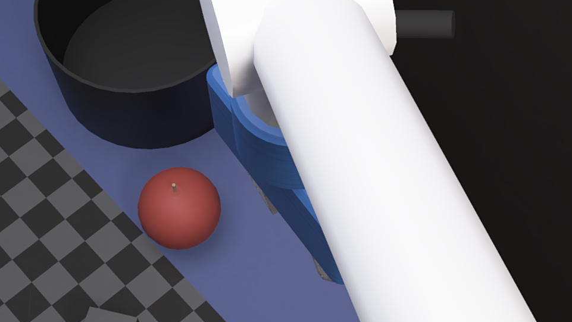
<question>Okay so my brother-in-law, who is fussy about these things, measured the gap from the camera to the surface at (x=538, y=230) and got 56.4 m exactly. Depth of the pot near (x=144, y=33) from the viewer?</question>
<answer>42.4 inches</answer>
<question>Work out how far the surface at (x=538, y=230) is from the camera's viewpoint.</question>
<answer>About 56.4 inches, going by the photo. Is 56.4 m a typo?</answer>
